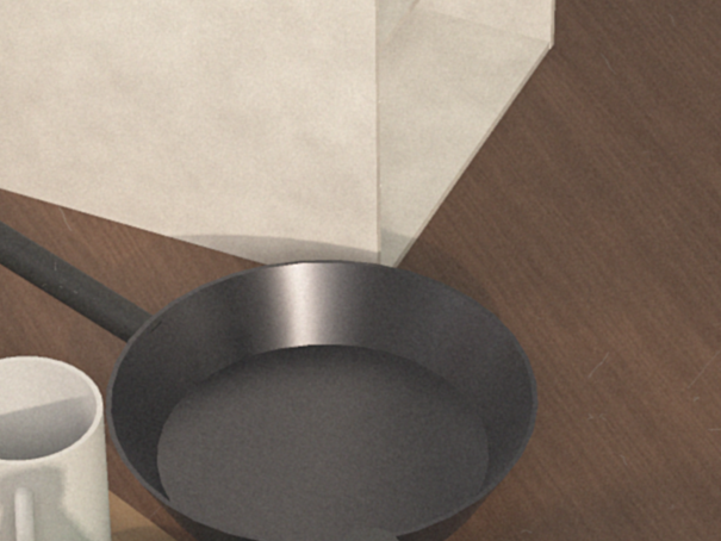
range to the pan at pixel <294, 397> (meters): 2.41
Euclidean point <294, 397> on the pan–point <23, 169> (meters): 0.25
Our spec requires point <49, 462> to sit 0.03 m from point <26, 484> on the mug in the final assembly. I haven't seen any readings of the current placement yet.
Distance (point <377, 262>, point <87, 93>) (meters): 0.2
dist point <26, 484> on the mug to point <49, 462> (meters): 0.02
